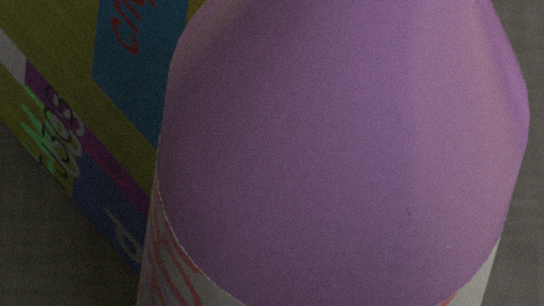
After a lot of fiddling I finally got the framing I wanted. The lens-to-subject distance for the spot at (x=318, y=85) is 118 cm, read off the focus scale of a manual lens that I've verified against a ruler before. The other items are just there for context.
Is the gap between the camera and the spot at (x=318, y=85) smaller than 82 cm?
nope

